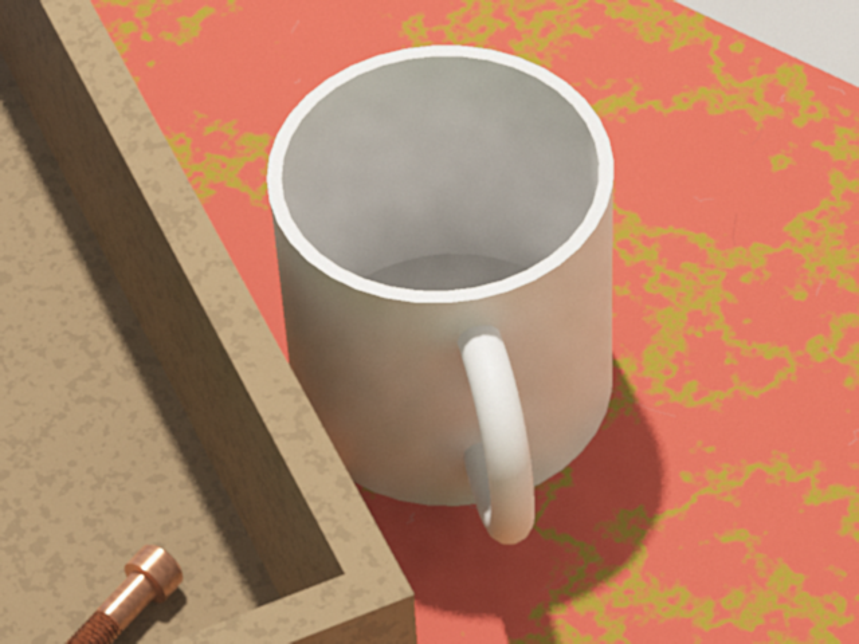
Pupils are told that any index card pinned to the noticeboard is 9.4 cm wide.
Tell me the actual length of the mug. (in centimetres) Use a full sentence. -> The longest visible dimension of the mug is 10.8 cm.
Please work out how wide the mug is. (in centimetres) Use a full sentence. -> Width-wise, the mug comes in at 7.7 cm.
